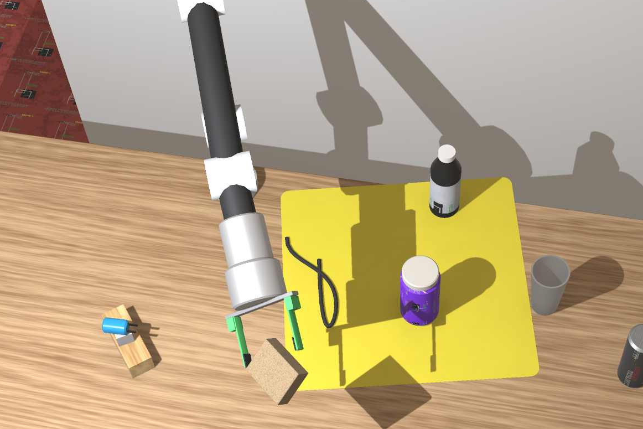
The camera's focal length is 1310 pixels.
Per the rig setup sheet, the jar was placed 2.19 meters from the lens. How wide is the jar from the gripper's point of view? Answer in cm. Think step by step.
Distance from the camera = 219.0 cm (your figure)
Opposite edges: (400, 290), (439, 290)
Apparent size = 439 - 400 = 39 px
Real size = distance from the camera · apparent size / focal length = 219.0 · 39 / 1310 = 6.5 cm
